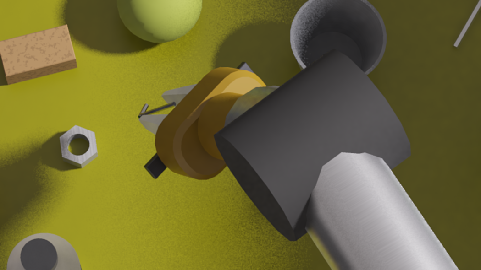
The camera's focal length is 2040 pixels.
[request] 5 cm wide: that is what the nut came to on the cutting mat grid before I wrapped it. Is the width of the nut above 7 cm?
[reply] no
